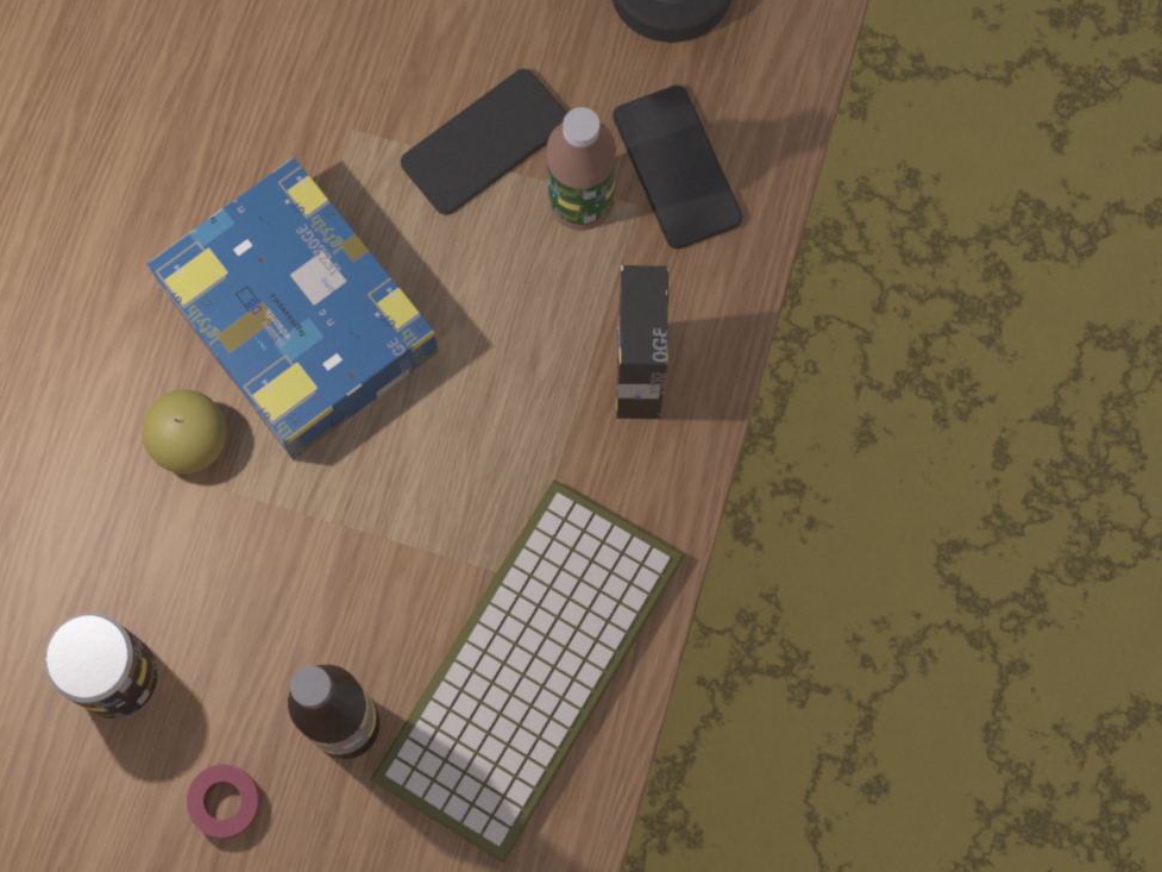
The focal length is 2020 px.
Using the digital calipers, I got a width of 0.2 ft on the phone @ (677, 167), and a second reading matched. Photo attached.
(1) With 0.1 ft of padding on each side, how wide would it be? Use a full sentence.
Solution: That would be 0.4 ft.
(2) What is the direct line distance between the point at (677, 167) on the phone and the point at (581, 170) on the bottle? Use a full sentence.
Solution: As the crow flies, the point at (677, 167) on the phone to the point at (581, 170) on the bottle is 0.4 ft.
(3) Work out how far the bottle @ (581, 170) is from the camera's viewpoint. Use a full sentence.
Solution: In camera coordinates, the bottle @ (581, 170) has a depth of 4.8 ft.
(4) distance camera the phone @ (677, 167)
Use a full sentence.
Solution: Seen from the camera, the phone @ (677, 167) lies at a depth of 5.2 ft.
